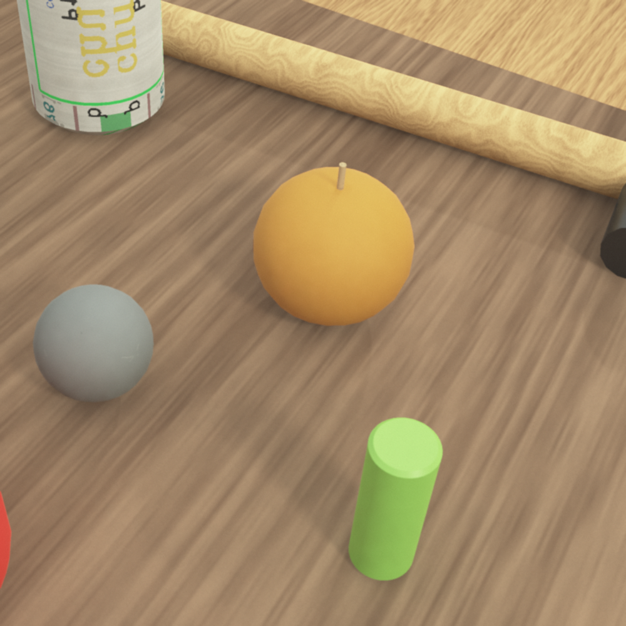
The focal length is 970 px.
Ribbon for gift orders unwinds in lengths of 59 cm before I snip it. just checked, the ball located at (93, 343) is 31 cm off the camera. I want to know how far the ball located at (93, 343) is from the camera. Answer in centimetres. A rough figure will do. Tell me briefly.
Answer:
The distance from the camera to the ball located at (93, 343) is 31 cm.
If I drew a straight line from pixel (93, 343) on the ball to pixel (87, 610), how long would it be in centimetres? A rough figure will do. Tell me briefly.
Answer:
The vector from pixel (93, 343) on the ball to pixel (87, 610) has a length of 8 cm.
